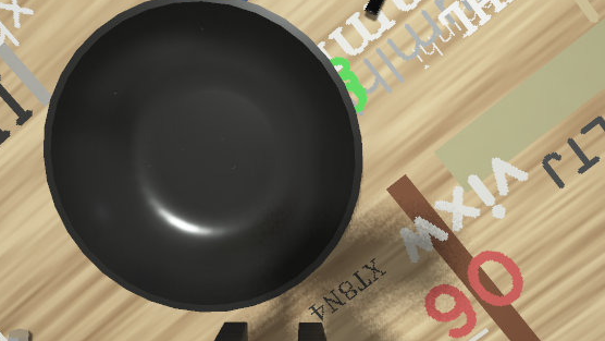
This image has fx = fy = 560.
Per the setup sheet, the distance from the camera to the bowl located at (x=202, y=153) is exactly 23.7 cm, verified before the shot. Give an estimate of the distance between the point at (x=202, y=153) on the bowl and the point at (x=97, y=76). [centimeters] I get 5.2 cm.
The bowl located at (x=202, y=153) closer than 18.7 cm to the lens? no
